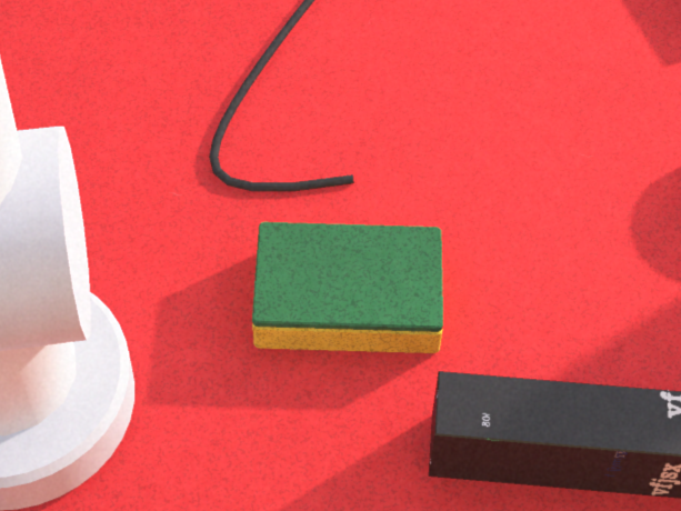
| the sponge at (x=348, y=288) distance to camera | 78 cm |
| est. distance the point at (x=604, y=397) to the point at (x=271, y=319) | 18.5 cm |
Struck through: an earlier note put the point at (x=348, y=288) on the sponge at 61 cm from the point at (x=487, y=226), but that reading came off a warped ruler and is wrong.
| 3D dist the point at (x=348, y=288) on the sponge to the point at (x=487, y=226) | 11.1 cm |
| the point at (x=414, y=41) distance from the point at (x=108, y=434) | 35.2 cm |
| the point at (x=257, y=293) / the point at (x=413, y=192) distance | 13.5 cm |
